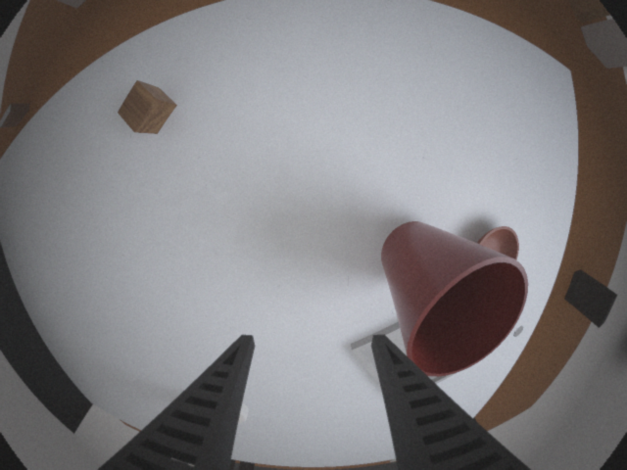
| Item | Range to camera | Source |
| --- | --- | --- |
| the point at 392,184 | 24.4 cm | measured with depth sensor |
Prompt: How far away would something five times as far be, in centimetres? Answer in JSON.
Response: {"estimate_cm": 122}

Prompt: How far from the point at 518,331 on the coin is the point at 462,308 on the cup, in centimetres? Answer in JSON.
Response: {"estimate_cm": 34.7}

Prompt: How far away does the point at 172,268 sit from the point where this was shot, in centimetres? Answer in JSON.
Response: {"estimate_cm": 28.2}

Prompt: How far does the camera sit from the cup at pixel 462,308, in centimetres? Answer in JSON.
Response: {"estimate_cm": 19.9}

